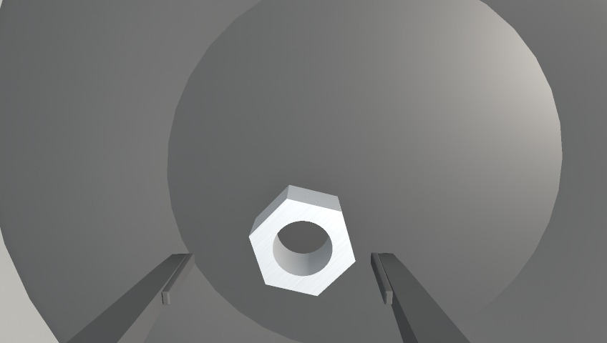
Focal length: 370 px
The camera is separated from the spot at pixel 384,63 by 126 mm.
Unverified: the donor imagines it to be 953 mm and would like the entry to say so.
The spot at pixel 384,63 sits 126 mm from the camera.
